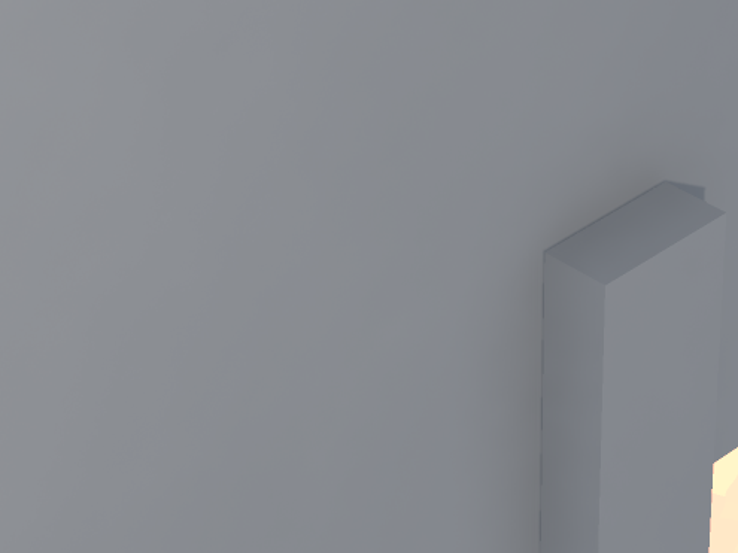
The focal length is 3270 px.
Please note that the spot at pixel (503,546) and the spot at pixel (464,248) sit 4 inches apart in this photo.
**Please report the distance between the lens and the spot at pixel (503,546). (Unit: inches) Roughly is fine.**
33

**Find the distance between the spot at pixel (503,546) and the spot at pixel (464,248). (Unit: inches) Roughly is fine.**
4

